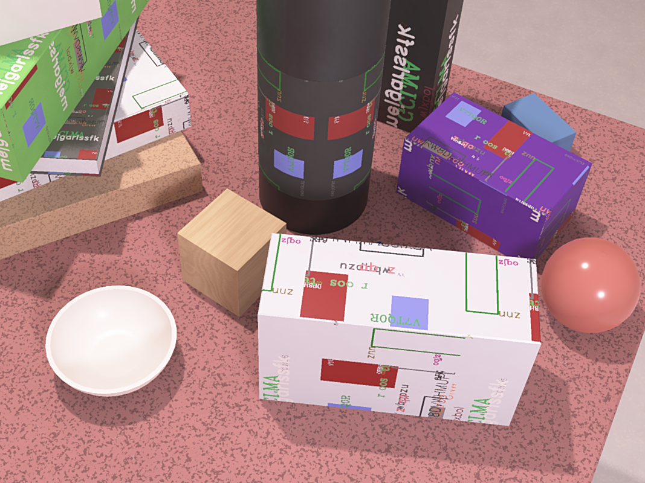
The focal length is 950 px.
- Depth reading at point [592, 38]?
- About 2.116 metres
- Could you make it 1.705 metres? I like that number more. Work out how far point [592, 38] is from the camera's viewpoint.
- About 2.116 metres
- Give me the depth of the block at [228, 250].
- About 0.655 metres
